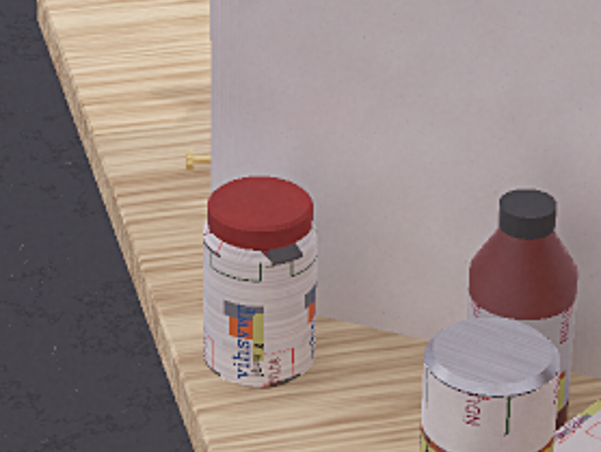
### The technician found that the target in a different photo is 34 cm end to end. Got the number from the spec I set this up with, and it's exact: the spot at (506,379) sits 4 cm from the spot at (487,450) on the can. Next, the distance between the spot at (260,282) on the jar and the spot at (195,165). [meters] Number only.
0.28

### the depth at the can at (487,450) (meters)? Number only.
1.39

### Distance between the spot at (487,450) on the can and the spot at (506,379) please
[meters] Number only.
0.04

